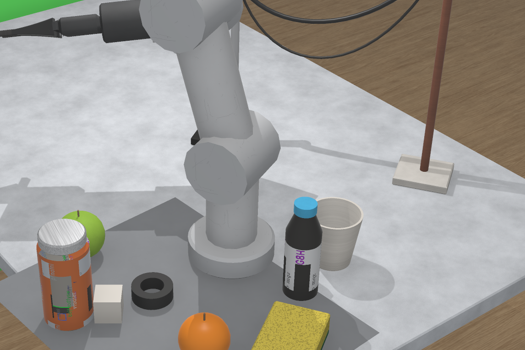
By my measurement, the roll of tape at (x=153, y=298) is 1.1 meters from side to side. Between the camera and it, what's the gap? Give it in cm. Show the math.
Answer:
1.1 meters can't be right, so I'll go by the picture.
Actual size: about 5.4 cm
Opposite edges: (131, 291), (172, 291)
Apparent size = 172 - 131 = 41 px
Focal length: about 1010 px
Depth = focal length * actual size / apparent size = 1010 * 5.4 / 41 = 133.0 cm
